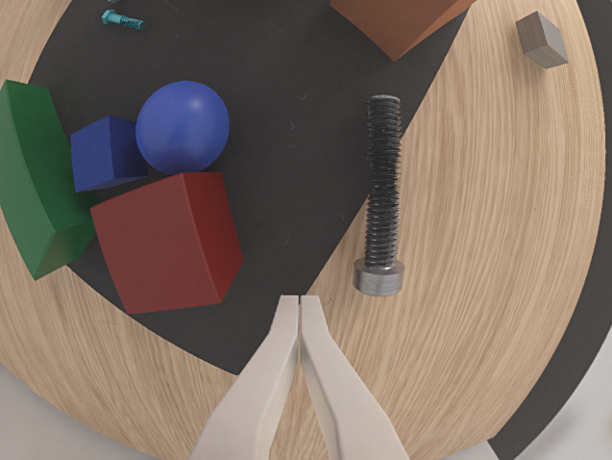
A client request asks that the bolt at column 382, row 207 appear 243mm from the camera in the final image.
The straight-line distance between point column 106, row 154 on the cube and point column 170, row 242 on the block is 56mm.
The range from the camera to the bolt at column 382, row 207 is 102mm.
